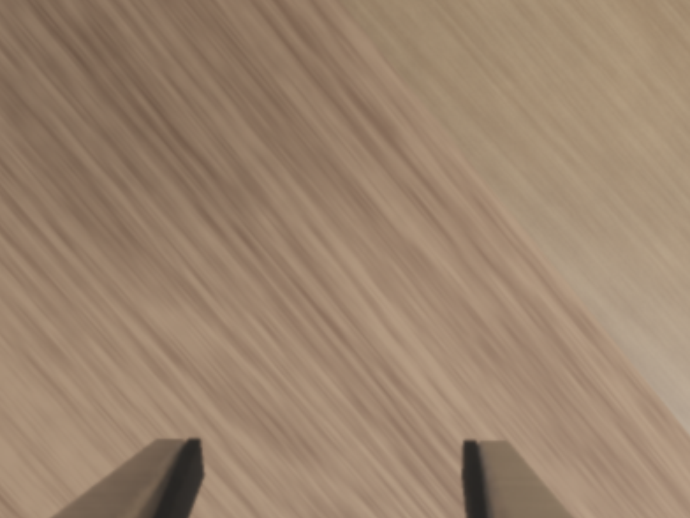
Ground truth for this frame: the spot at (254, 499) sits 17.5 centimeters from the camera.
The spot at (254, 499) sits 17.5 centimeters from the camera.
